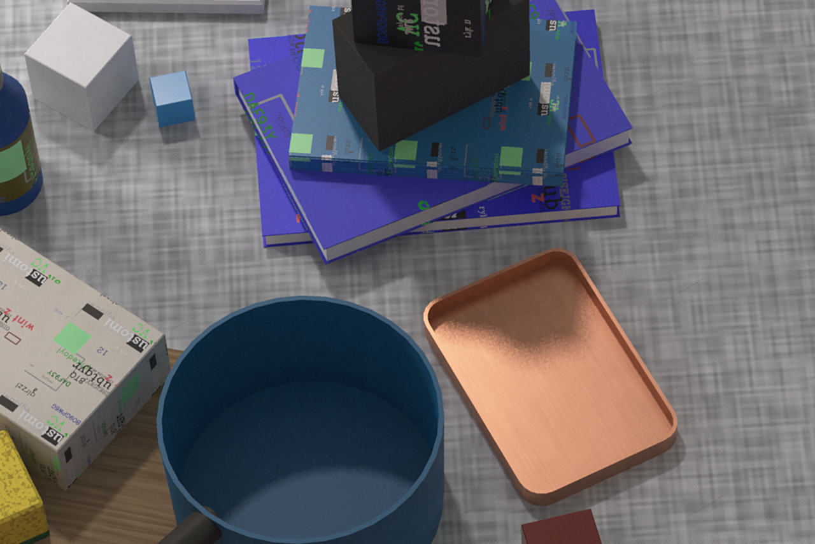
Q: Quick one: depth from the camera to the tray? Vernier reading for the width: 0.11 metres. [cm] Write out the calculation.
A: Actual size ≈ 11.0 cm, as given
Opposite edges: (475, 420), (623, 331)
Size in the image = √((623 − 475)² + (420 − 331)²) = 173 px
Focal length ≈ 3820 px
Distance = focal length × actual size ÷ size in the image = 3820 × 11.0 ÷ 173 = 242.9 cm
